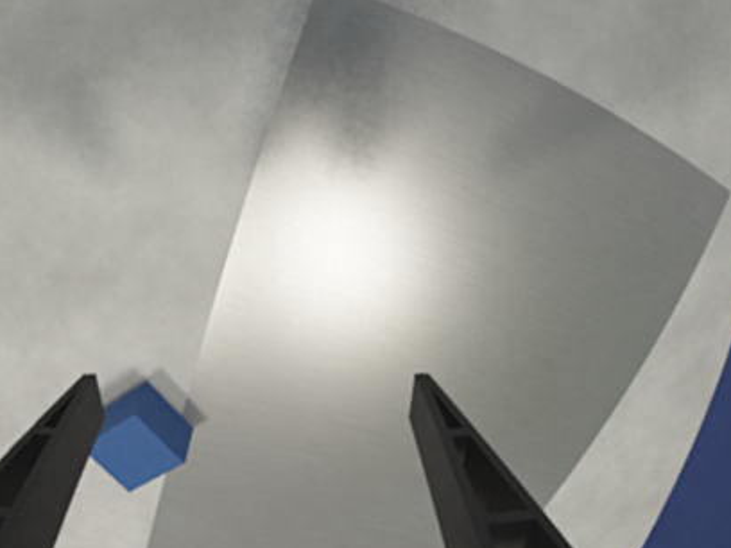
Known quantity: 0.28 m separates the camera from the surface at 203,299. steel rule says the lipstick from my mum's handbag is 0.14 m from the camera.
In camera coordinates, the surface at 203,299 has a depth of 0.28 m.
